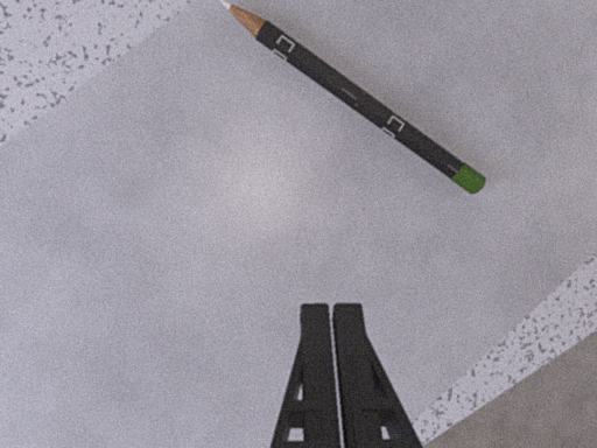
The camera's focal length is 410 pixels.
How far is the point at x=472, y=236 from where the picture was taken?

Around 8 in.

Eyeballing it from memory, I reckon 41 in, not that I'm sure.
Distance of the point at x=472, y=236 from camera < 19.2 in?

Yes.

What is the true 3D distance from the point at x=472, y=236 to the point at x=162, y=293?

Around 5.9 in.

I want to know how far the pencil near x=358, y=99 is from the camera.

Around 7.2 in.

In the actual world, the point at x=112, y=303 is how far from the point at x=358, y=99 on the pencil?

Around 5.6 in.

